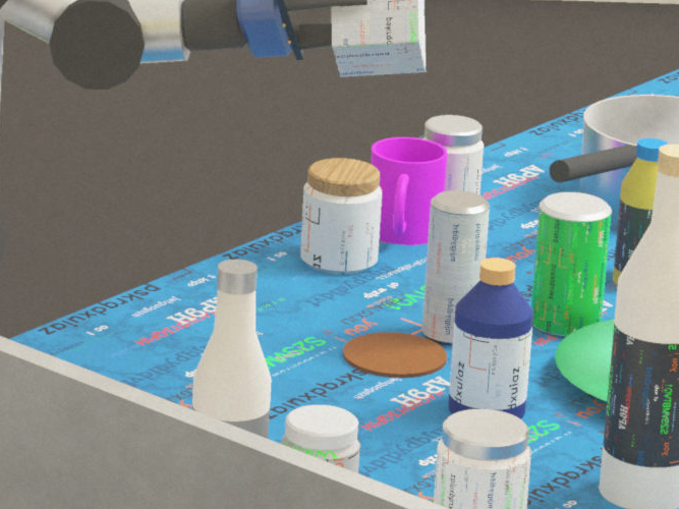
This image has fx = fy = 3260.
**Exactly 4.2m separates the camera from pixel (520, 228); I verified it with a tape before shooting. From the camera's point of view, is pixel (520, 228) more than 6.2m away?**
nope

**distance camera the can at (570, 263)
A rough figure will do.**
3.8m

